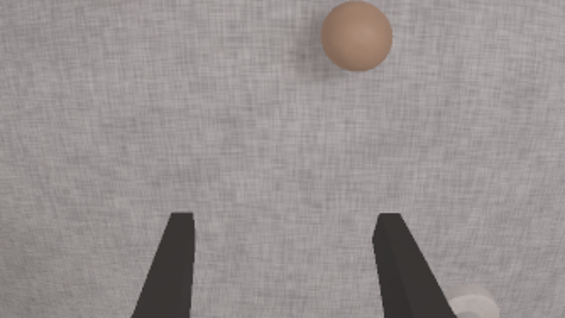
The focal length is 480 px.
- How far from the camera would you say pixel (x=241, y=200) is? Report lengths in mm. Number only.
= 469
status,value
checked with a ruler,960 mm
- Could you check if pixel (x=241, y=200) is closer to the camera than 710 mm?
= nope
